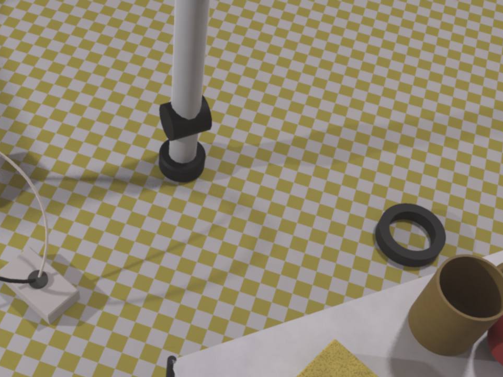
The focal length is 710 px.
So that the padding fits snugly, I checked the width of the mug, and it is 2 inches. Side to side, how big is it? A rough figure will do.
2 inches
